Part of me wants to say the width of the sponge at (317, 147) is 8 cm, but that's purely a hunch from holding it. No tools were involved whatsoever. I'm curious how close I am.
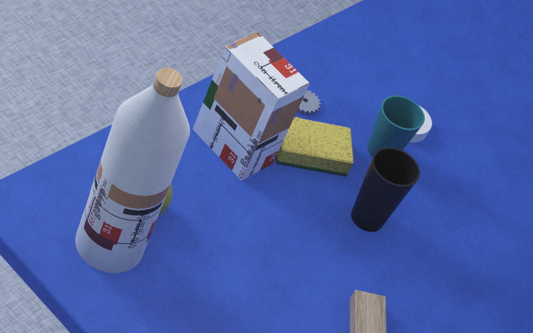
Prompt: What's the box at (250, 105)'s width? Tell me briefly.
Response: Approximately 12 cm.

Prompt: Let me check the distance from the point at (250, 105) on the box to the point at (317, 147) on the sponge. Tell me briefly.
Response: 16 cm

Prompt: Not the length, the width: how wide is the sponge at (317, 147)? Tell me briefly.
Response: Probably around 10 cm.

